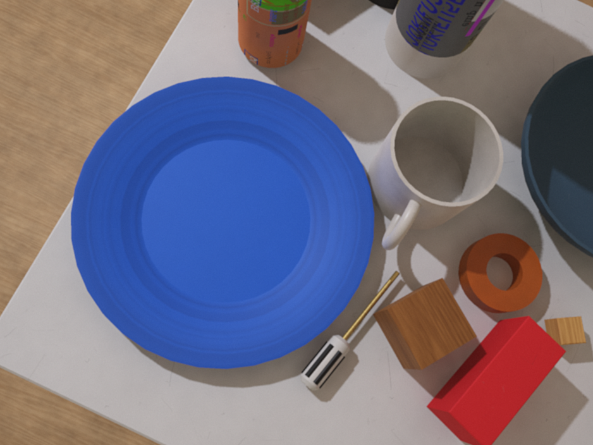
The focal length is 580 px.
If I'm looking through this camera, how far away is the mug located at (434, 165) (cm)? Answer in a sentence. The camera depth at the mug located at (434, 165) is 51.6 centimeters.
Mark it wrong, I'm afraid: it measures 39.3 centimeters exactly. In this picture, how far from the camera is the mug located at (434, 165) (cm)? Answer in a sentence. Measured from the camera, the mug located at (434, 165) is 39.3 centimeters away.
